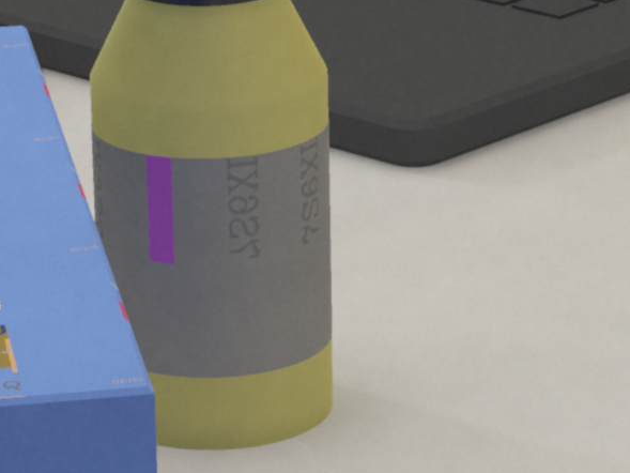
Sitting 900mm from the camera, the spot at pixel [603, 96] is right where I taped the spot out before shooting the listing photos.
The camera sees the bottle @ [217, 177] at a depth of 683mm.
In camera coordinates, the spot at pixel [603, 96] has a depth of 900mm.
